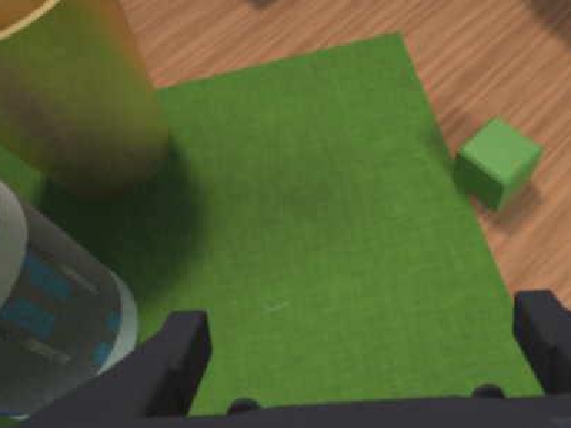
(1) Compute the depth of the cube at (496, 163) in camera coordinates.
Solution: 20.9 cm
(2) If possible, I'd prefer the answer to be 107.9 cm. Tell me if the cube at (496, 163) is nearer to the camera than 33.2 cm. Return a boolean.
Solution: true
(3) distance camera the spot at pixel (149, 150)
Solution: 25 cm
